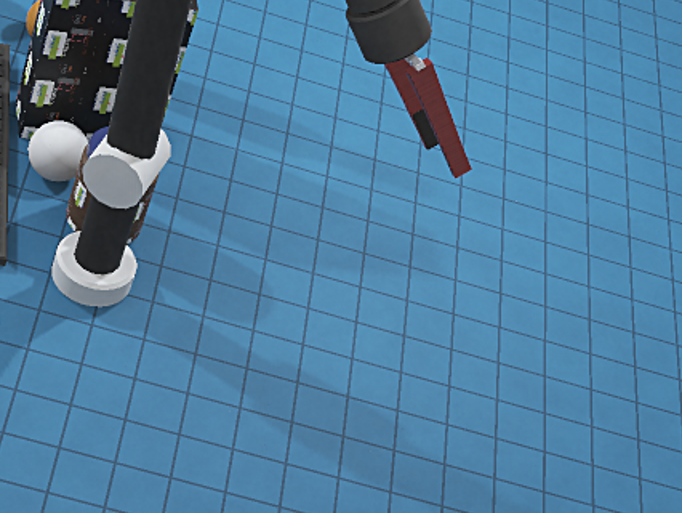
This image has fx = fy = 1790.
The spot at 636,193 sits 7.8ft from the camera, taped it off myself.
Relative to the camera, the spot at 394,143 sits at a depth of 7.5ft.
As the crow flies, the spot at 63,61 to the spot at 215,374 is 1.3ft.
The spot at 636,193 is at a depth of 7.8ft.
